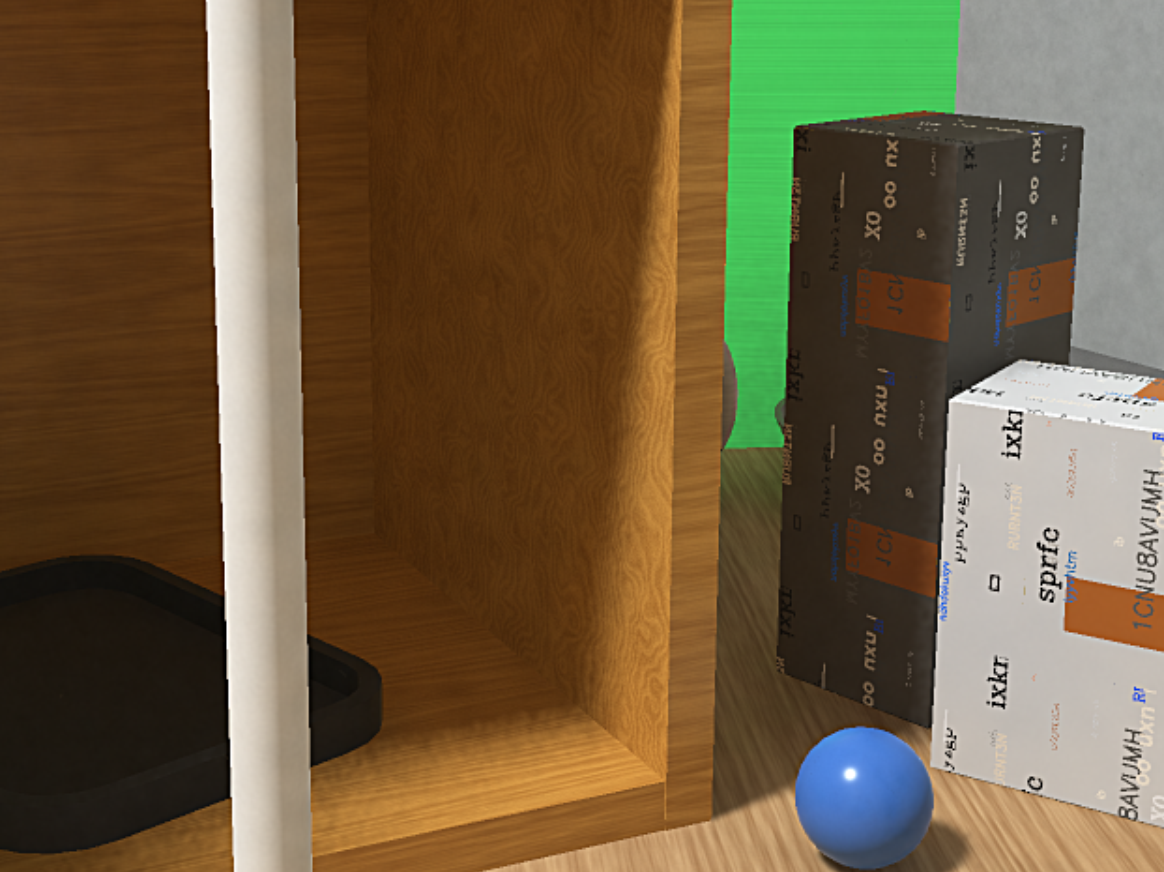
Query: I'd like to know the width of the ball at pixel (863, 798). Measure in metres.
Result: 0.038 m
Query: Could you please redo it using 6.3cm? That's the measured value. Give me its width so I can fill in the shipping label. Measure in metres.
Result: 0.063 m
